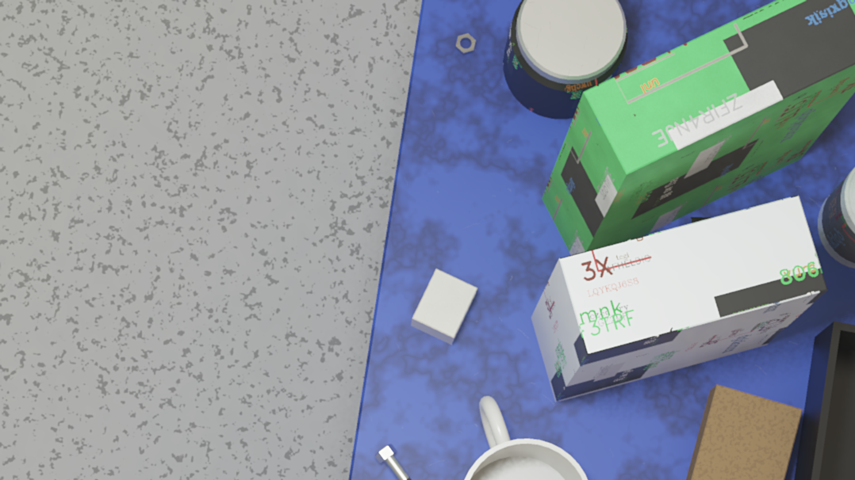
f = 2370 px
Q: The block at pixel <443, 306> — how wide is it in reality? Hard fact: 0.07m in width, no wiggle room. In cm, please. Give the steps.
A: Real size = 7.0 cm (as stated)
Answer: 7.0 cm
